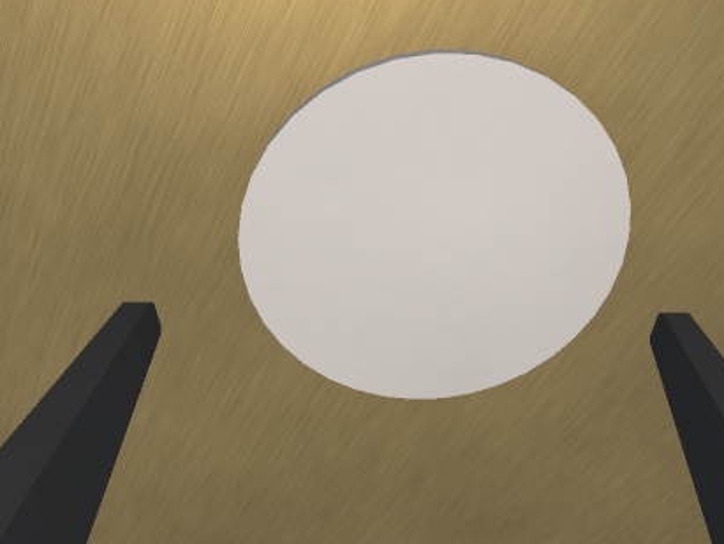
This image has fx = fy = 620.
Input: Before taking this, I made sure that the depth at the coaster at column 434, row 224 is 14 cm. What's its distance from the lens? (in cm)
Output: 14 cm
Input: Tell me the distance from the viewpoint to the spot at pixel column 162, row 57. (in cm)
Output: 12 cm
